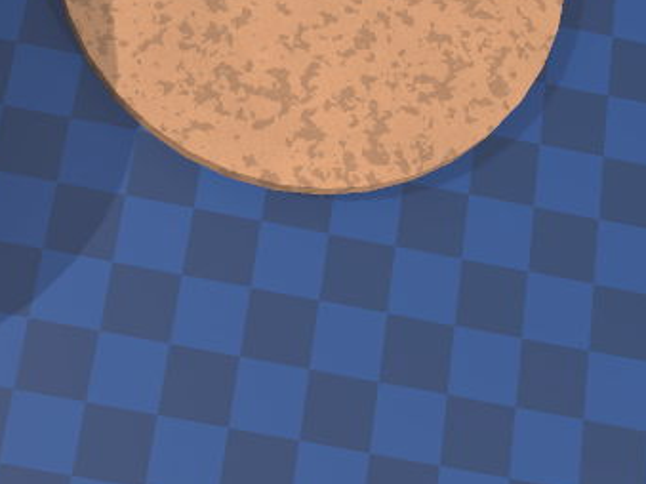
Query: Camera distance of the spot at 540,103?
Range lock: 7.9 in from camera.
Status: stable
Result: 7.9 in.
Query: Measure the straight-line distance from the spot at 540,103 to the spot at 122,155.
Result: ~2.5 in.
